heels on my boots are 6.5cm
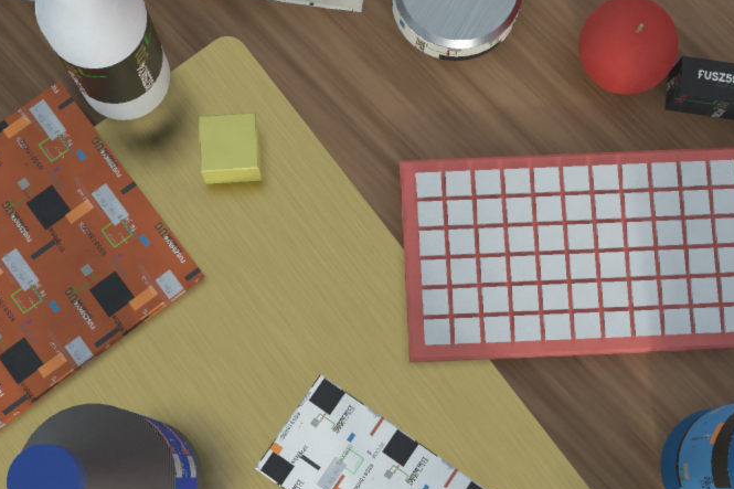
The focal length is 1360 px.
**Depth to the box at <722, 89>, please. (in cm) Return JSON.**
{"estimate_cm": 86.7}

